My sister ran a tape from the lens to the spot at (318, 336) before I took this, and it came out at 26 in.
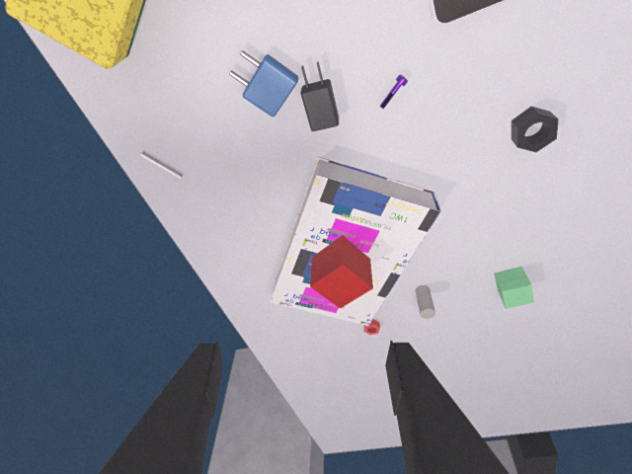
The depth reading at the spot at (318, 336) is 26 in.
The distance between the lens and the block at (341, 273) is 17 in.
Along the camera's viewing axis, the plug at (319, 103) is 15 in out.
